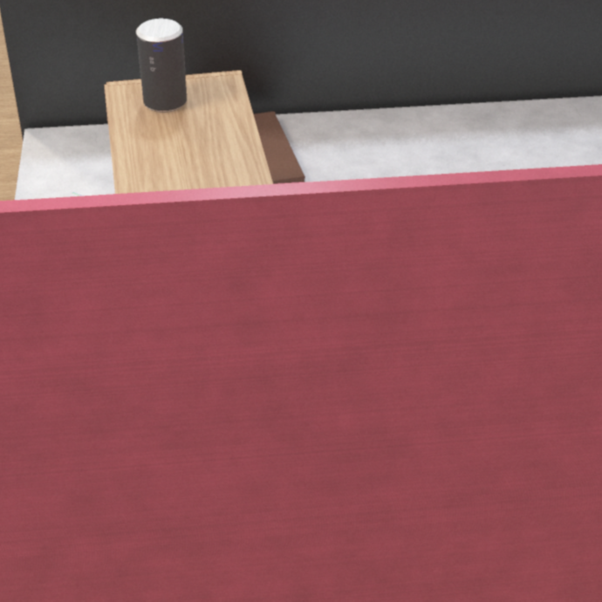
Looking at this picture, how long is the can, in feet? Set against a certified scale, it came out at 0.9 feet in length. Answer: 0.9 feet
